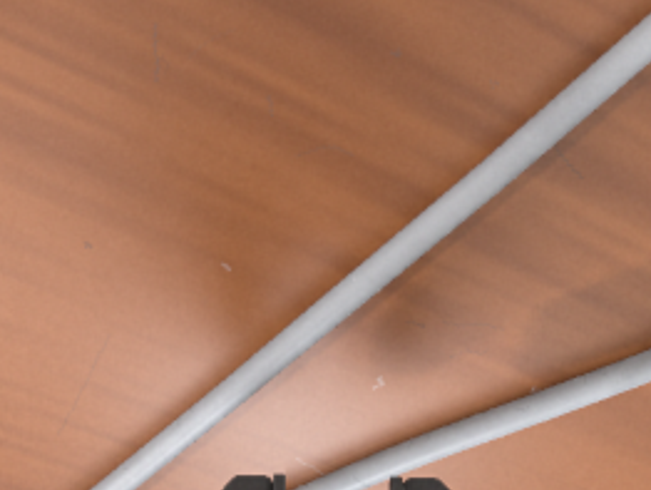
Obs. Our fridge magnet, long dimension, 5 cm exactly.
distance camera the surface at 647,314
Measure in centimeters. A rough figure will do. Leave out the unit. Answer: 14
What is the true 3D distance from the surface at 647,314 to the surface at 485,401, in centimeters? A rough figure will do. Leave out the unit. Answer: 3
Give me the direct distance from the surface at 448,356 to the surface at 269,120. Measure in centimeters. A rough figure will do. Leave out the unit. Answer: 5
